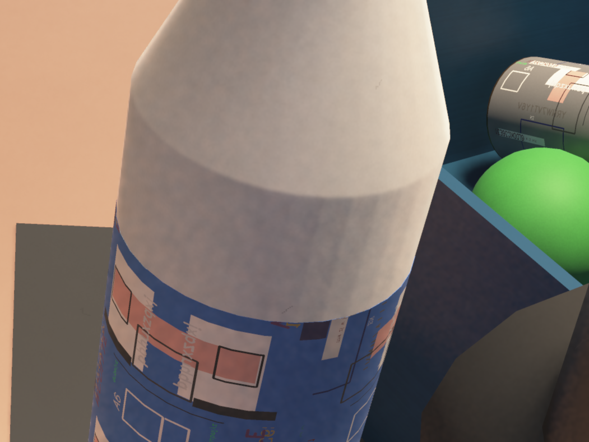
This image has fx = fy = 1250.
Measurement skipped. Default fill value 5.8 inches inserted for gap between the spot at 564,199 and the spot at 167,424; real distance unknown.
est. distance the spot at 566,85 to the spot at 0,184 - 10.1 inches
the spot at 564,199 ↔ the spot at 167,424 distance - 10 inches
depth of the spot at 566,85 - 22.1 inches
